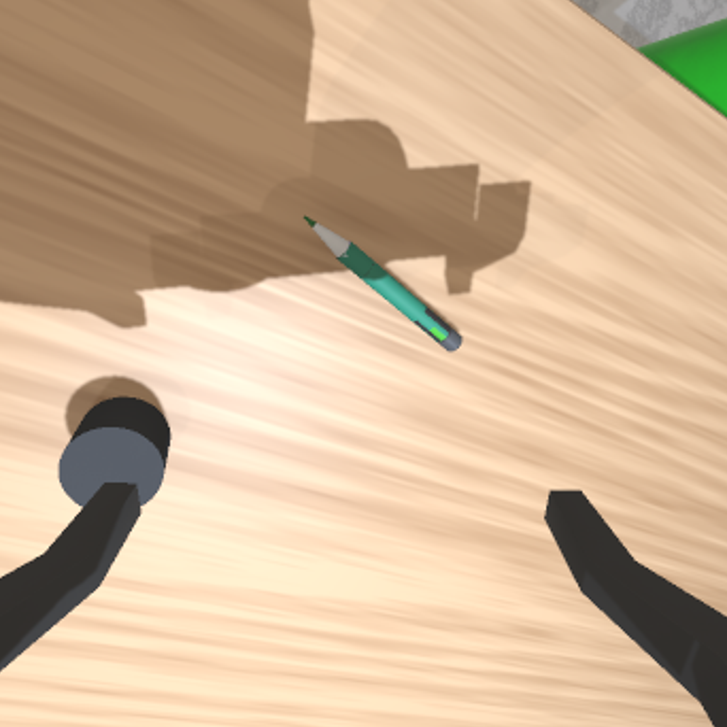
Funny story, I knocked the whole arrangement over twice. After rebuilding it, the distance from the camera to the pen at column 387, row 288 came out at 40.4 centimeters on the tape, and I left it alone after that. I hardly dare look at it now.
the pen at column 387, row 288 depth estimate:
40.4 centimeters
